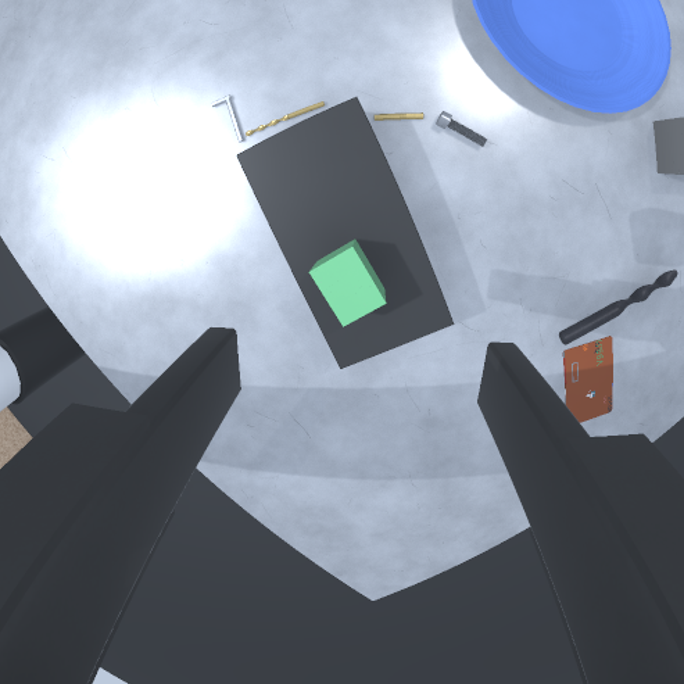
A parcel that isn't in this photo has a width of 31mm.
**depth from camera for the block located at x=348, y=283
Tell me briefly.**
Roughly 221mm from the viewpoint.

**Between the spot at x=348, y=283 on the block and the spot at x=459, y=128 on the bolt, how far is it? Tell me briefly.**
About 149mm apart.

